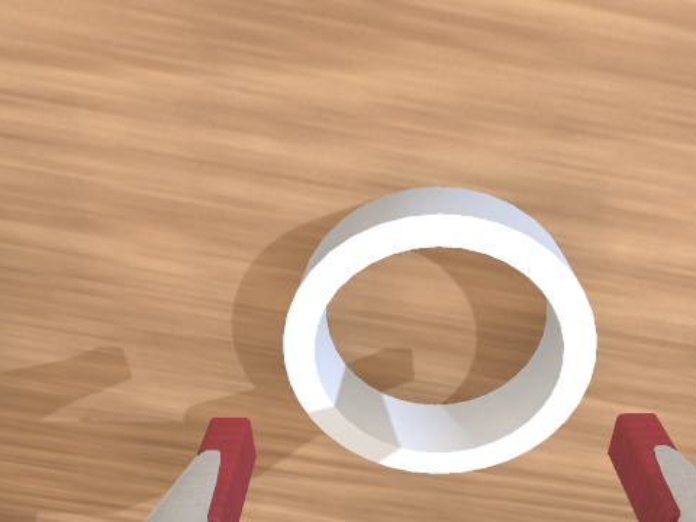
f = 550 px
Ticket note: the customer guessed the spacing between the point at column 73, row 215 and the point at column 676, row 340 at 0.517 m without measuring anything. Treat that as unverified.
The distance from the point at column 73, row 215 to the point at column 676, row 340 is 0.207 m.
